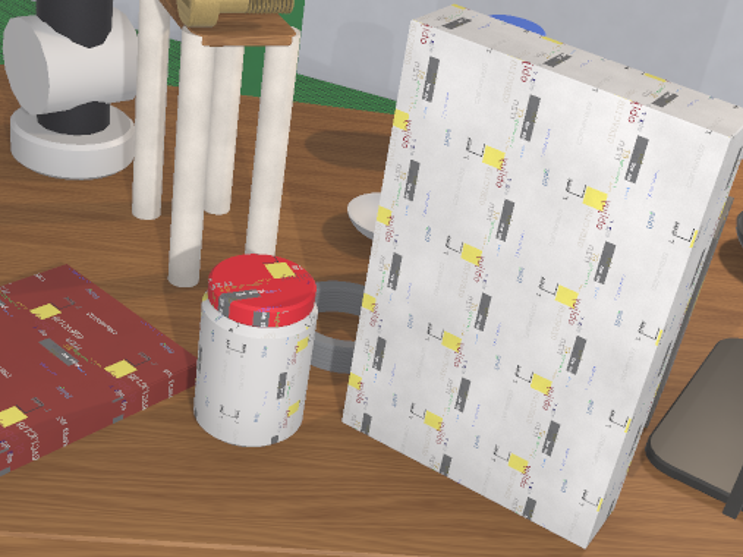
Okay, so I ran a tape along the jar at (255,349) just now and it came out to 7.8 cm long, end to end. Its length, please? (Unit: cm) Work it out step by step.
True size ≈ 7.8 cm (from the question)
No estimate is needed, so the answer is 7.8 cm.
